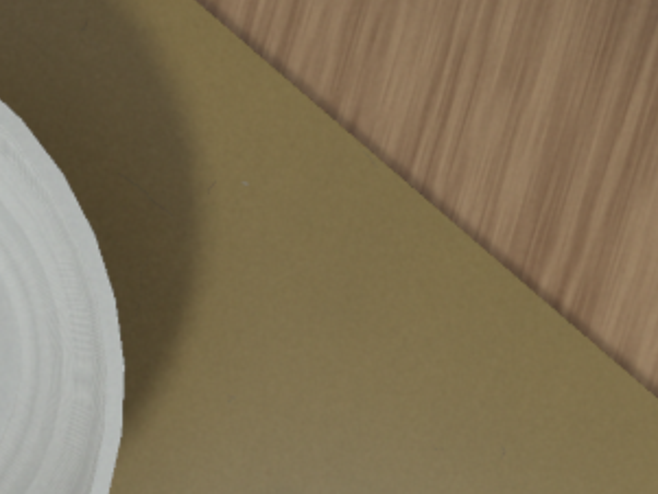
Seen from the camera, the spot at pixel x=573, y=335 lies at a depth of 24.7cm.
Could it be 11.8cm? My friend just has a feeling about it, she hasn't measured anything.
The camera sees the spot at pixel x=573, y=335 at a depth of 24.7cm.
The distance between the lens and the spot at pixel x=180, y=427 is 25.8cm.
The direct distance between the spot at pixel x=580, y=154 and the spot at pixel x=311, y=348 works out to 6.7cm.
